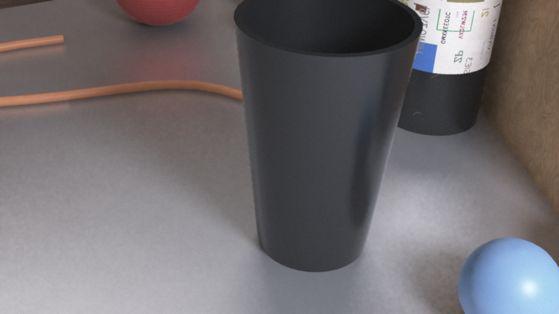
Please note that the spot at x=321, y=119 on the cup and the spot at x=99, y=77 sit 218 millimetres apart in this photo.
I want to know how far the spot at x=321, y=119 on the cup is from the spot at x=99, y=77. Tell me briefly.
The answer is 218 millimetres.
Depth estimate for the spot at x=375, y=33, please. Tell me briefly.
The depth is 266 millimetres.
